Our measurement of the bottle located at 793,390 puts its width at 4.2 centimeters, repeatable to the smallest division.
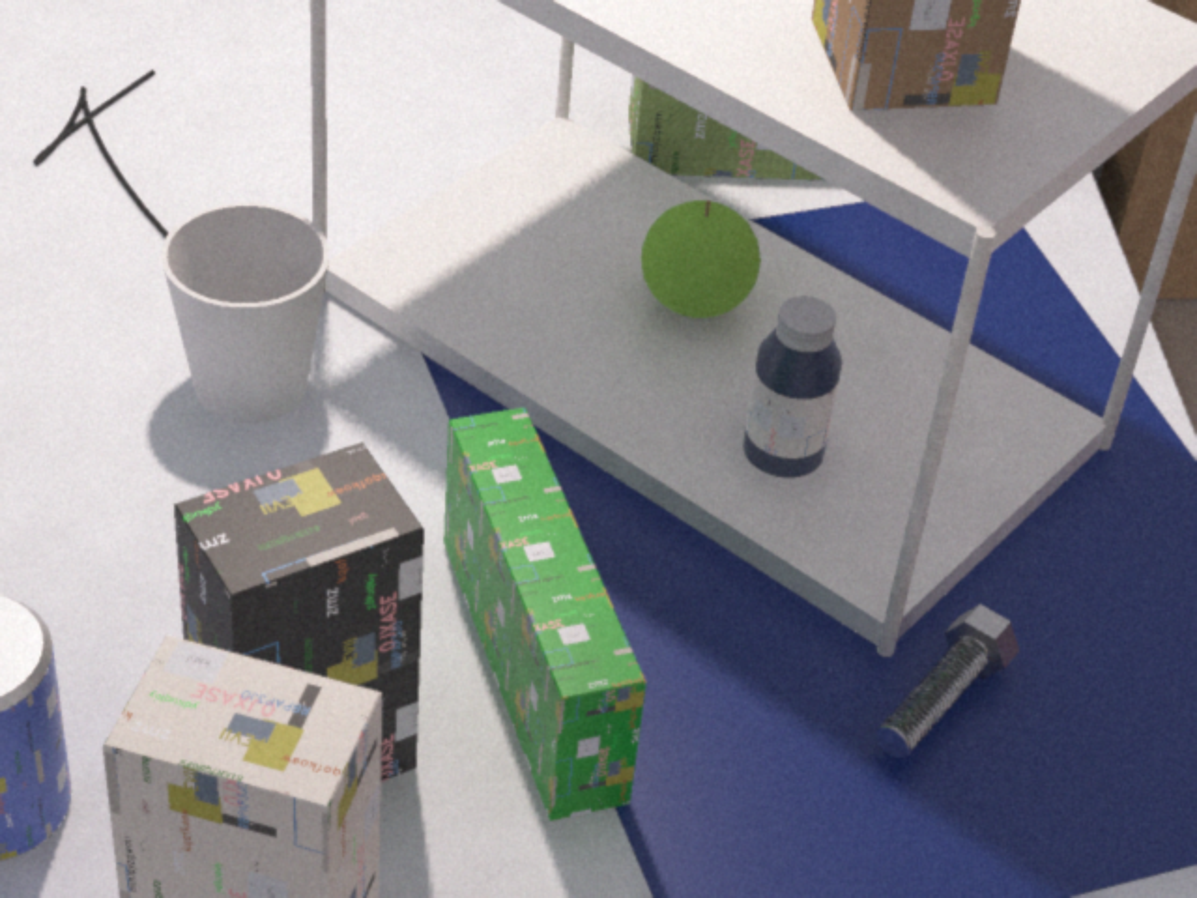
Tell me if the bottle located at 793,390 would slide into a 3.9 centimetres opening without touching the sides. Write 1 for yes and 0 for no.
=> 0
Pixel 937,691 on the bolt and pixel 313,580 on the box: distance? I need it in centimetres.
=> Measured in 3D, the distance from pixel 937,691 on the bolt to pixel 313,580 on the box is 33.3 centimetres.
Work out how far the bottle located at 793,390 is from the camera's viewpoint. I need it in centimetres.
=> The depth of the bottle located at 793,390 is 120.7 centimetres.
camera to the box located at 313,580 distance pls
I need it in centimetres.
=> Measured from the camera, the box located at 313,580 is 98.4 centimetres away.
